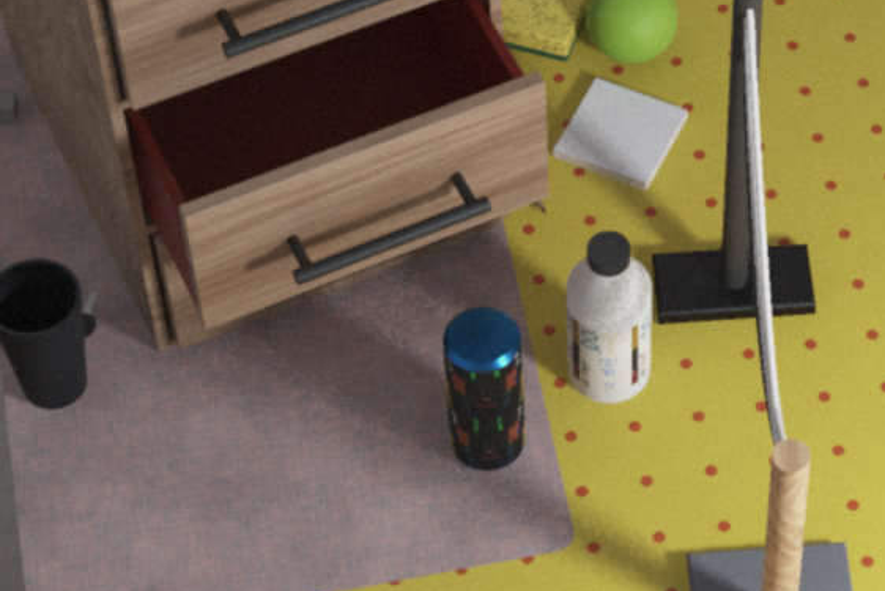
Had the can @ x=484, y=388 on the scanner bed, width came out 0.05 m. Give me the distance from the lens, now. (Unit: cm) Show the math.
Real size = 5.0 cm (from the question)
Edges: (448, 391), (521, 386)
Size in the image = √((521 − 448)² + (391 − 386)²) = 73 px
Focal length ≈ 3180 px
Distance = focal length × real size ÷ size in the image = 3180 × 5.0 ÷ 73 = 217.8 cm
